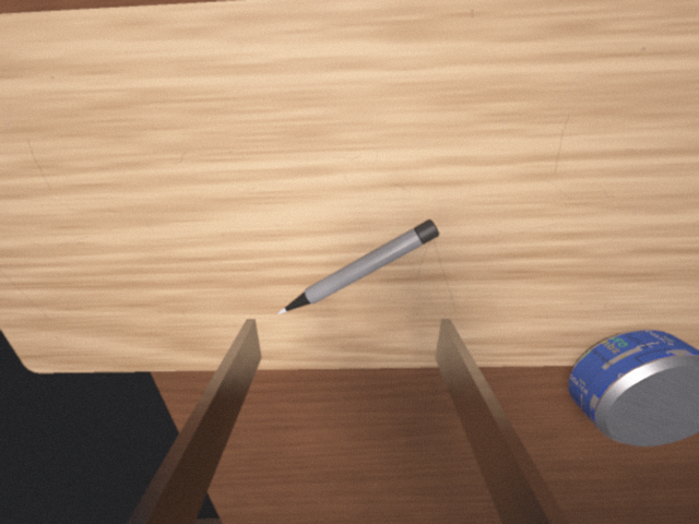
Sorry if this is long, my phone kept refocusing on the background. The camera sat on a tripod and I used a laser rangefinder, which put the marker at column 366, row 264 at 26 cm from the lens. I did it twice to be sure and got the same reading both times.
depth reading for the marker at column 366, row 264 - 26 cm.
